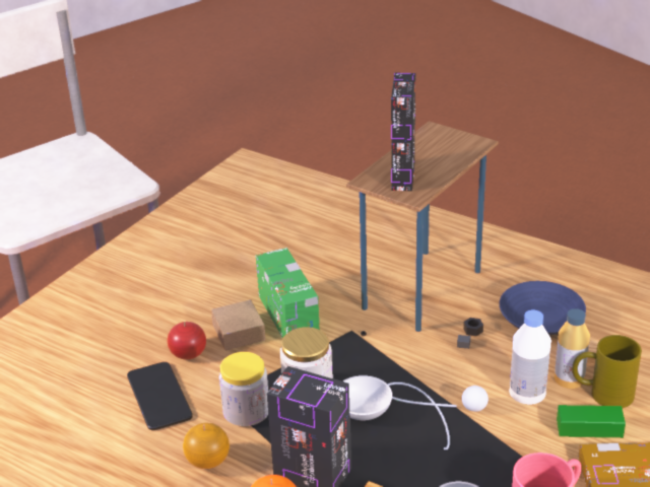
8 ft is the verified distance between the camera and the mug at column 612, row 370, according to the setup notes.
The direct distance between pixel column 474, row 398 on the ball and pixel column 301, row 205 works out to 3 ft.
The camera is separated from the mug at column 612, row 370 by 8 ft.
